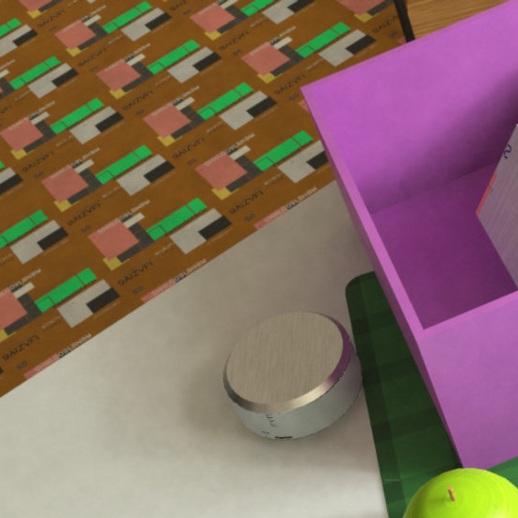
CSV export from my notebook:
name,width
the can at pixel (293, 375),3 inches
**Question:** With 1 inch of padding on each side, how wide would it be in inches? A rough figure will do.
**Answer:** 5 inches

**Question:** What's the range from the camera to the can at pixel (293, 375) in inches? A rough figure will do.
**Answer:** 31 inches

